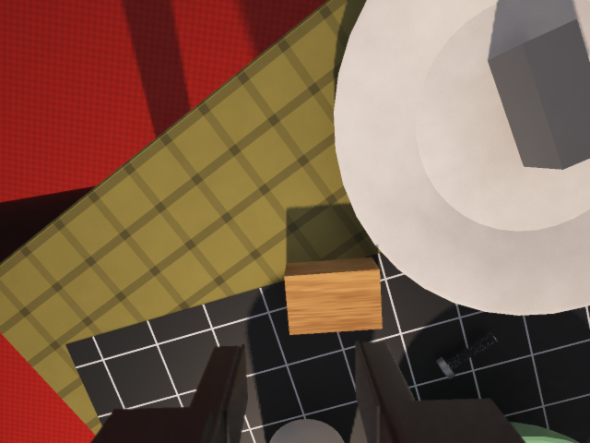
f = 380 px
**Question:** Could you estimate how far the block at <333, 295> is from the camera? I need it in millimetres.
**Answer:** Approx. 251 millimeters

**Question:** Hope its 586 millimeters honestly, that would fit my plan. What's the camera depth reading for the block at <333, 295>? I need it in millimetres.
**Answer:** Approx. 251 millimeters

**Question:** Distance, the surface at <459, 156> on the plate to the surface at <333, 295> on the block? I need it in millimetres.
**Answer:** Approx. 127 millimeters

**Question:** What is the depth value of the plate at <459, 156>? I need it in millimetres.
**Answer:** Approx. 258 millimeters

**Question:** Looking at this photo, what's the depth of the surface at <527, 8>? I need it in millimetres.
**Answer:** Approx. 240 millimeters

